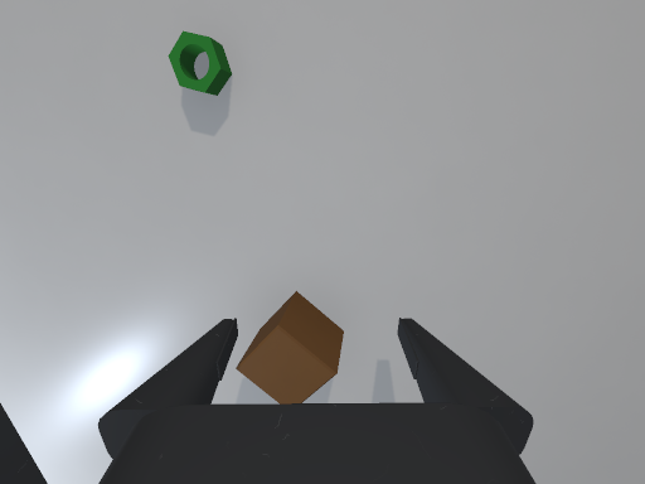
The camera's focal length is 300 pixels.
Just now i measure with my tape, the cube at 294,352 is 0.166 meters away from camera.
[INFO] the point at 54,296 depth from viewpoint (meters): 0.24
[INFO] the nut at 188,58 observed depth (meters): 0.163
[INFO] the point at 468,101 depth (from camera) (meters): 0.153
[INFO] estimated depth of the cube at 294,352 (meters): 0.166
